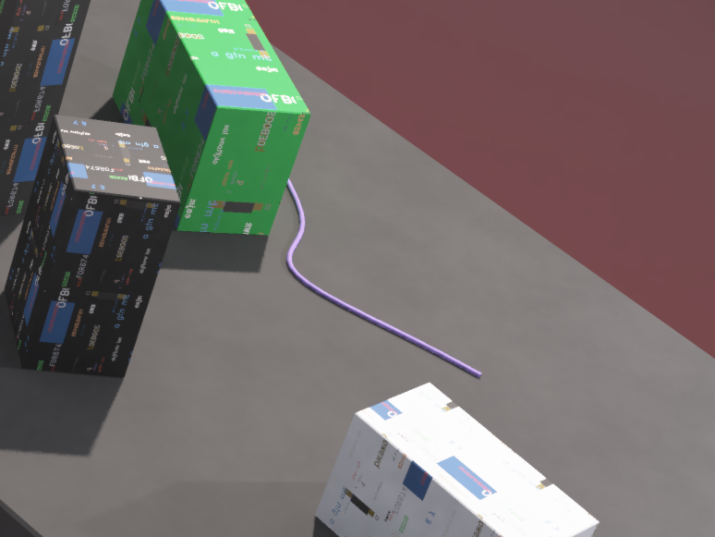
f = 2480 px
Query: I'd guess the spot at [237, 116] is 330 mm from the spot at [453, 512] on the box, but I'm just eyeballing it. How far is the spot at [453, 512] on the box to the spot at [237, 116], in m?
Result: roughly 0.35 metres
